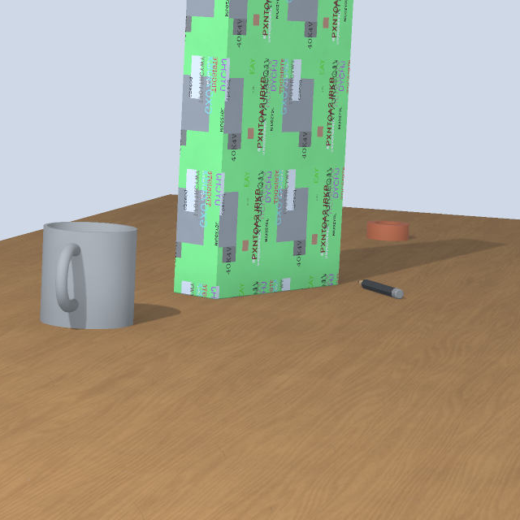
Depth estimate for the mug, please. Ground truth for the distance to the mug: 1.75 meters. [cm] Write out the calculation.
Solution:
Depth ≈ 175.0 cm (given)
Answer: 175.0 cm
